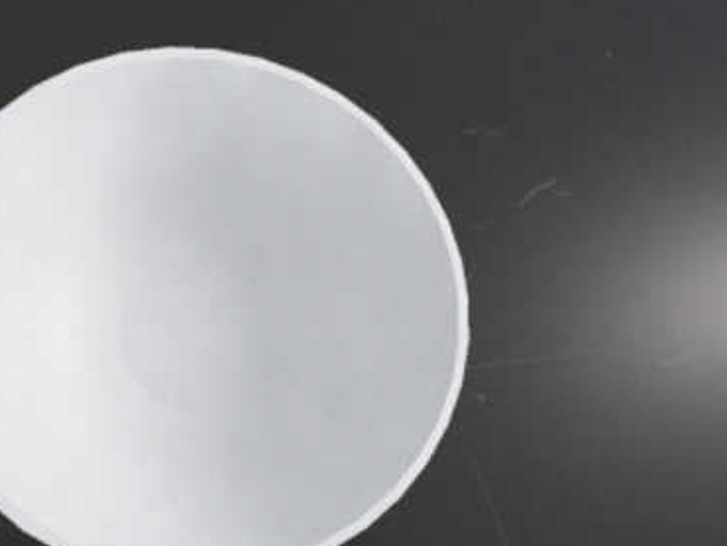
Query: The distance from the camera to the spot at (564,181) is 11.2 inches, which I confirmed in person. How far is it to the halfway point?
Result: 5.6 inches
